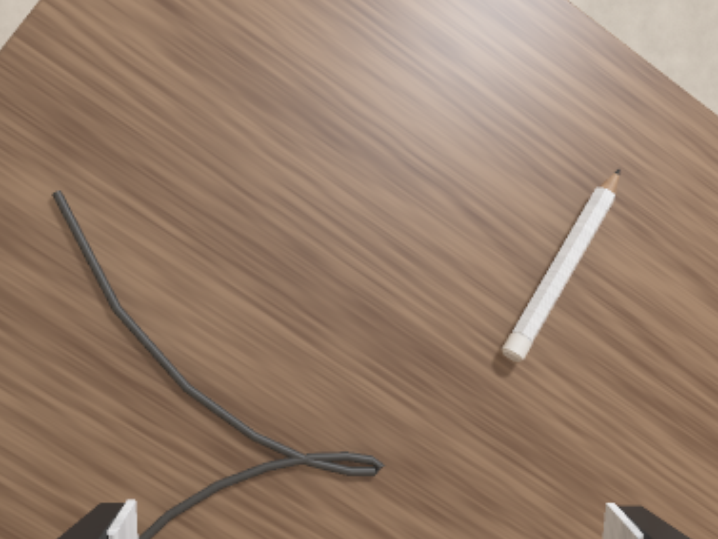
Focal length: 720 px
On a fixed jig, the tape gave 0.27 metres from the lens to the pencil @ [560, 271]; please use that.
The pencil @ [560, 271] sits 0.27 metres from the camera.
